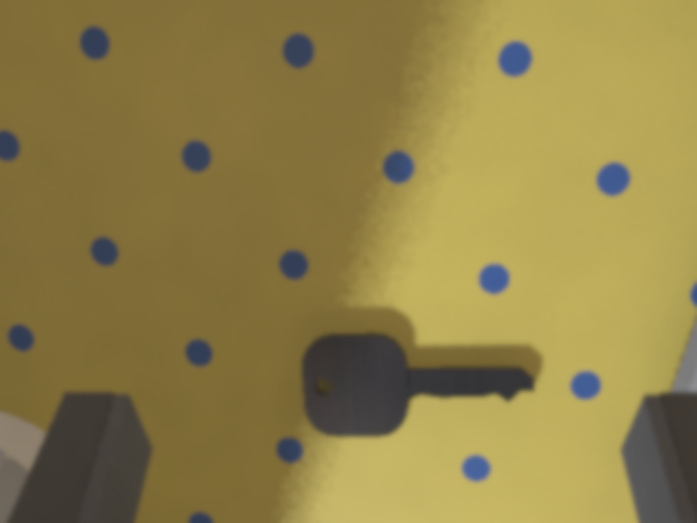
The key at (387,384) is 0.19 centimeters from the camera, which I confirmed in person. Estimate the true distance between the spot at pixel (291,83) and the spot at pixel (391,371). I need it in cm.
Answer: ~6.4 centimeters
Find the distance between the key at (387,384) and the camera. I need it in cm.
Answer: Roughly 16.2 centimeters. The 0.19 centimeters figure must have the wrong number or unit.
